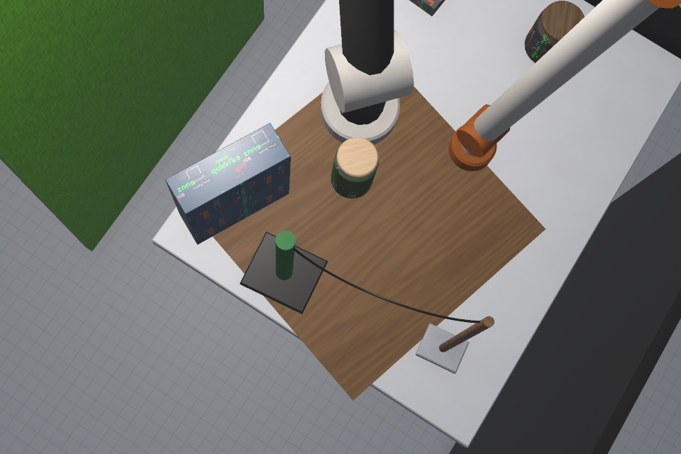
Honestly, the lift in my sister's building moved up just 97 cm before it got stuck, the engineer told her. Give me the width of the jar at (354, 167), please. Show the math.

Depth: about 132.7 cm
Edge pixels: (334, 160), (374, 175)
Apparent size = sqrt((374 - 334)^2 + (175 - 160)^2) = 43 px
Focal length: about 900 px
Physical size = depth * apparent size / focal length = 132.7 * 43 / 900 = 6.3 cm
